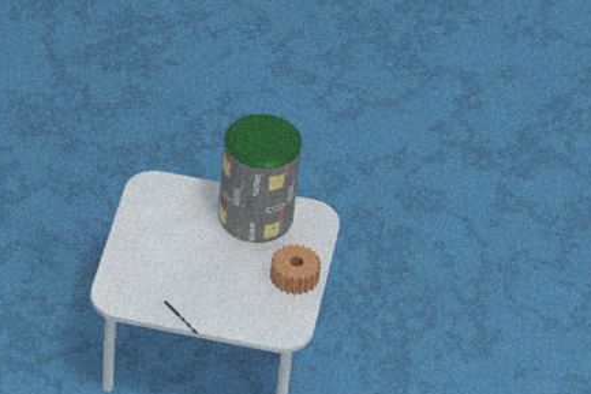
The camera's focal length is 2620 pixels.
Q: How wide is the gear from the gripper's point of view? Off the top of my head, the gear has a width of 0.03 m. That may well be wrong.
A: Approximately 0.05 m.
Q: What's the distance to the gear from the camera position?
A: It's 2.49 m away.
